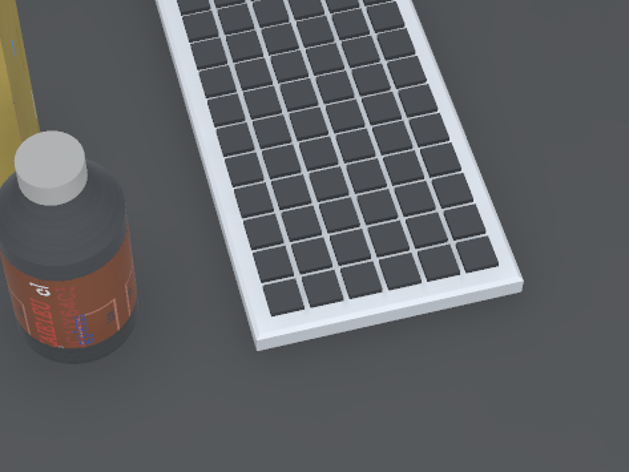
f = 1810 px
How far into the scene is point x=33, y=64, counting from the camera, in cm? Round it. About 95cm.
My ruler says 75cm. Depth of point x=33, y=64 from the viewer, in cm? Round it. 75cm.
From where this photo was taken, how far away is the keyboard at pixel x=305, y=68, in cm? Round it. About 73cm.
